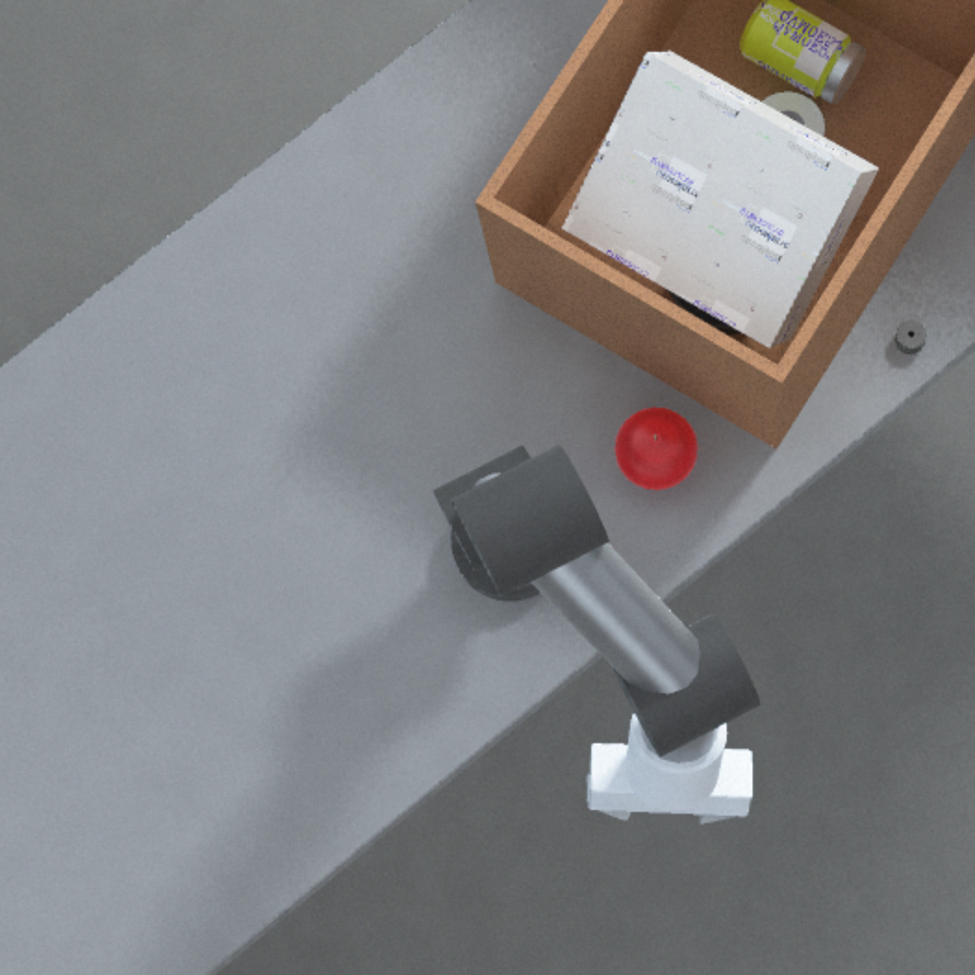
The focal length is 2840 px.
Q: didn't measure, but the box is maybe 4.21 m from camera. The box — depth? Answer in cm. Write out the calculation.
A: True size: about 21.9 cm
Endpoints: (606, 136), (829, 261)
Apparent size = sqrt((829 - 606)^2 + (261 - 136)^2) = 256 px
Depth = focal length * true size / apparent size = 2840 * 21.9 / 256 = 243.0 cm
